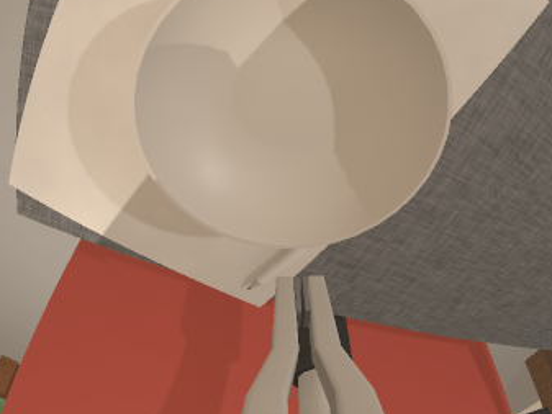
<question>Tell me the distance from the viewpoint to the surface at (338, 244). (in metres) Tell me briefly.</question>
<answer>The camera is 0.336 metres from the surface at (338, 244).</answer>
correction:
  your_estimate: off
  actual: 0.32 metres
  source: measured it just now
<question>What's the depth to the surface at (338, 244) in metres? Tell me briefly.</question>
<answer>0.32 metres.</answer>
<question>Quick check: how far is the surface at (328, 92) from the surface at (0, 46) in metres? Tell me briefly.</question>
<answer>Straight line: 1.236 metres.</answer>
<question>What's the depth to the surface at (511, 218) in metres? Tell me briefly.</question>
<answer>It's 0.308 metres away.</answer>
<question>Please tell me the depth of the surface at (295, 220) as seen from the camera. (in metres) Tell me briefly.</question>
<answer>It's 0.259 metres away.</answer>
